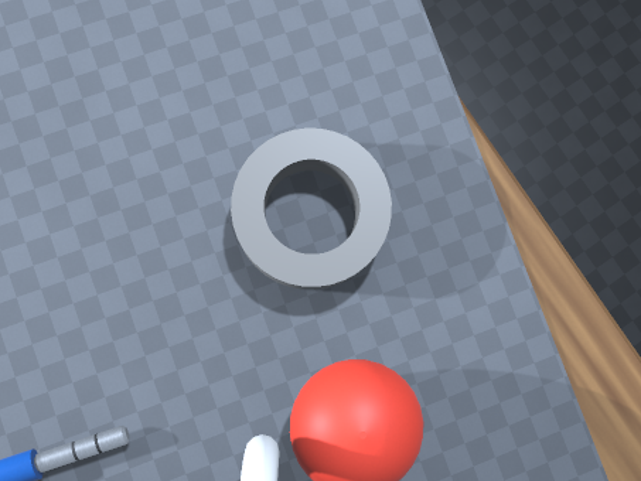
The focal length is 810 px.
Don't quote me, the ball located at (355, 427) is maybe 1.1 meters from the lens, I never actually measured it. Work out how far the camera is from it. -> About 0.239 meters.
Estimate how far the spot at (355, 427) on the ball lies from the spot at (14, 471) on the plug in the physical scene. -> About 0.112 meters.
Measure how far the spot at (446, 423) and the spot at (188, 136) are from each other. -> About 0.136 meters.
